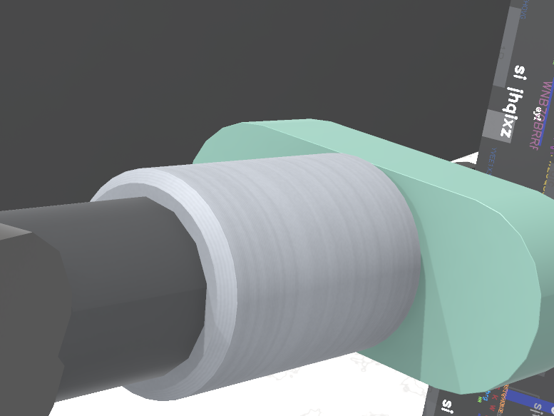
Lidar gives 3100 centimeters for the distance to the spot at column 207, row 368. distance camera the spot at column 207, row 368 3100 centimeters can't be right. It looks like about 30.4 centimeters.
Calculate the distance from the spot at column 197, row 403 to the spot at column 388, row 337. 46.3 centimeters.
